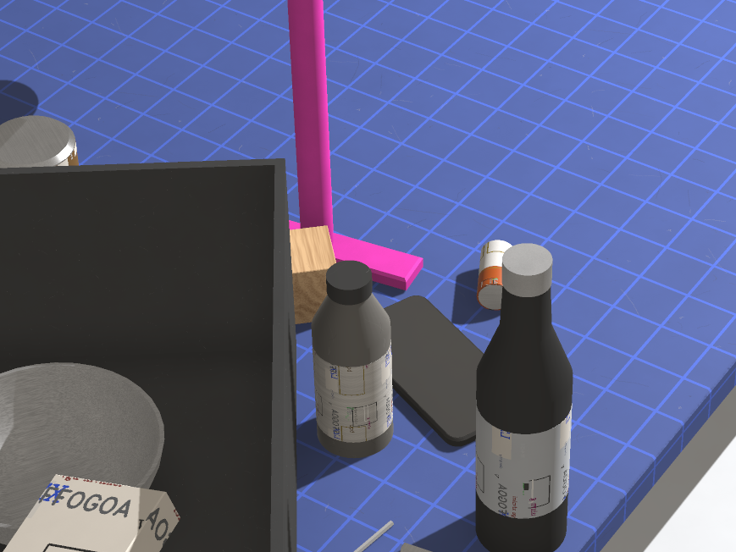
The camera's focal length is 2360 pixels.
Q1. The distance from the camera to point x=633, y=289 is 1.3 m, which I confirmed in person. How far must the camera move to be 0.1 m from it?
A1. 1.2 m.

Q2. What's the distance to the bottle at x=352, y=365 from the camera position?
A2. Roughly 1.16 m.

